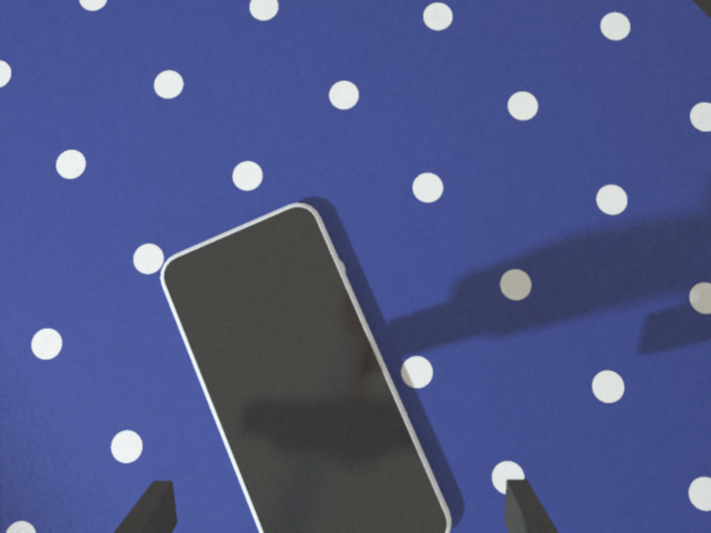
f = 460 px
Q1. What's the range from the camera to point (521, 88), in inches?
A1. 8.1 inches

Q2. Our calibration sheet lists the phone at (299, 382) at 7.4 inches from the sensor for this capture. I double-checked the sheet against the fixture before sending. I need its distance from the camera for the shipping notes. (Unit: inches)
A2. 7.4 inches

